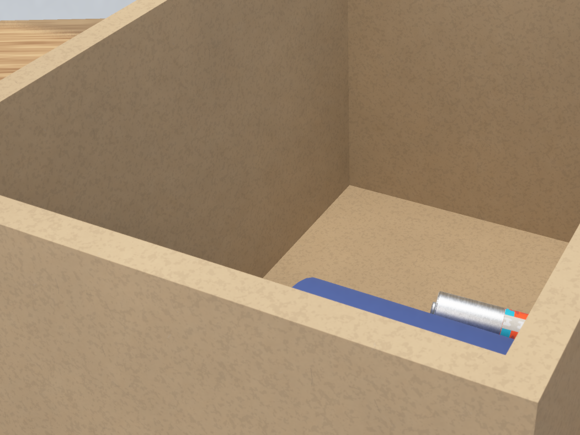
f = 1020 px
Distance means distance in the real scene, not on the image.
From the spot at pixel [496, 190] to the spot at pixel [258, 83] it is 151 mm.
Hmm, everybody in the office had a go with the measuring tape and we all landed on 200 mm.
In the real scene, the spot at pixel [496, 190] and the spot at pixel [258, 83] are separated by 200 mm, point to point.
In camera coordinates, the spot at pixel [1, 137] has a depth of 431 mm.
